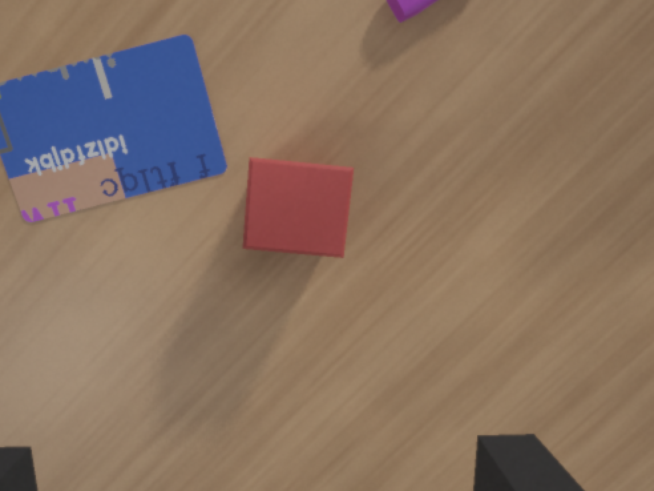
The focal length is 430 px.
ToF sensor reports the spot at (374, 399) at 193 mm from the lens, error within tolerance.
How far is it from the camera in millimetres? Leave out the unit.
193

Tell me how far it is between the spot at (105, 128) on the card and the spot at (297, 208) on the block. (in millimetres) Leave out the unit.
92

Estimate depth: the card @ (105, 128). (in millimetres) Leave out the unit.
164

